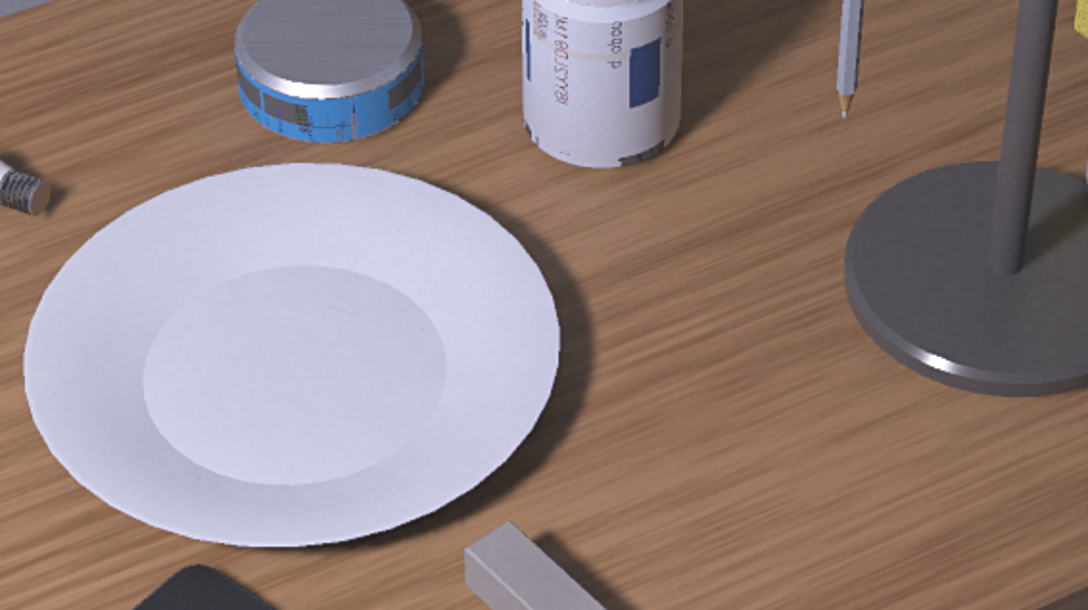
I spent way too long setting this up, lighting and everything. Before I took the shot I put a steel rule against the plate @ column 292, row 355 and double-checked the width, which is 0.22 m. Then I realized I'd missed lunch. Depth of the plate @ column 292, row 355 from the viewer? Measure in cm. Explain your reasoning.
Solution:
Actual size ≈ 22.0 cm, as given
Endpoints: (25, 354), (557, 354)
Apparent size = 557 − 25 = 532 px
Focal length ≈ 3060 px
Distance = focal length × actual size ÷ apparent size = 3060 × 22.0 ÷ 532 = 126.5 cm
